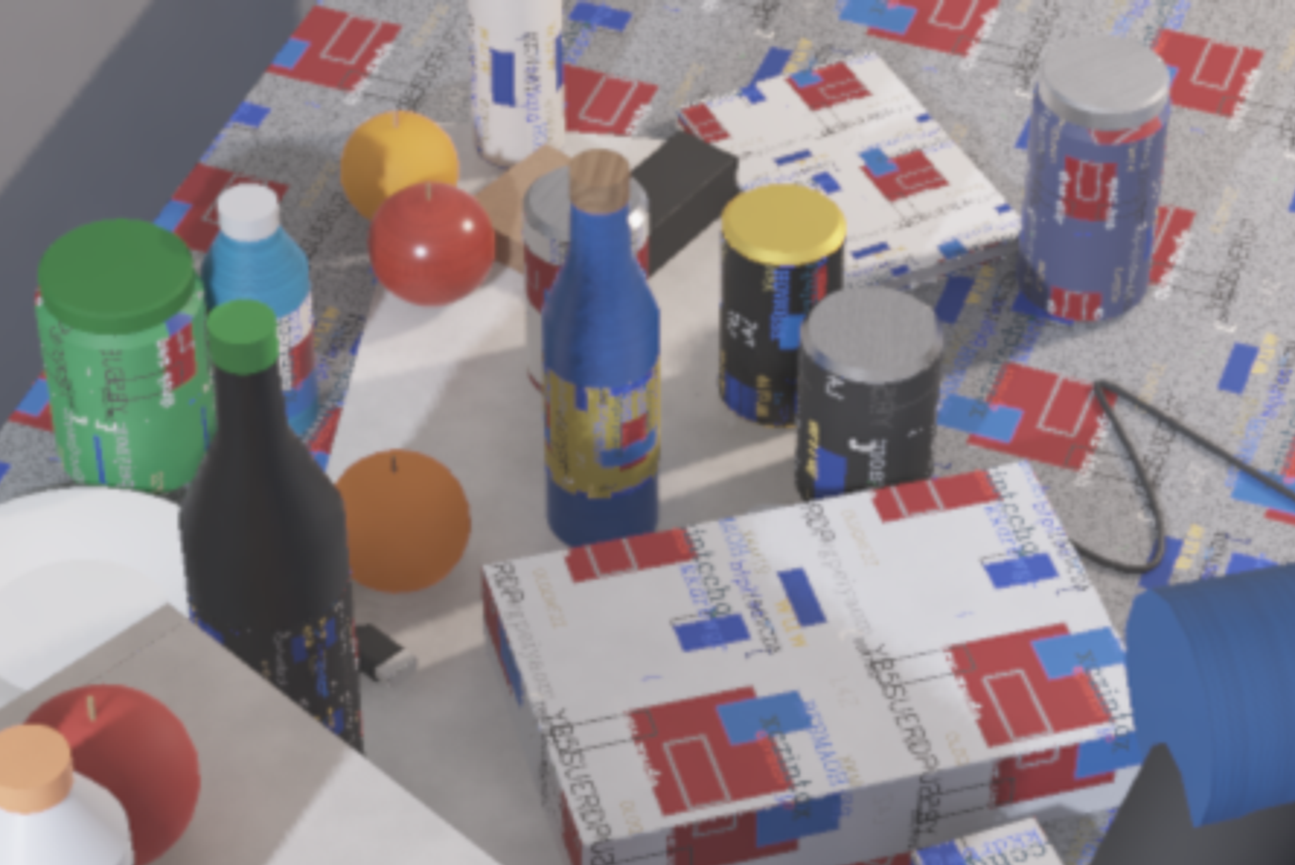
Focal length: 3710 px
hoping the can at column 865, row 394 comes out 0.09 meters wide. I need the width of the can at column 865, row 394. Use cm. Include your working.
Depth ≈ 191.1 cm
Endpoints: (797, 392), (937, 398)
Span in pixels = sqrt((937 - 797)^2 + (398 - 392)^2) = 140 px
Real span = depth * span in pixels / focal length = 191.1 * 140 / 3710 = 7.2 cm
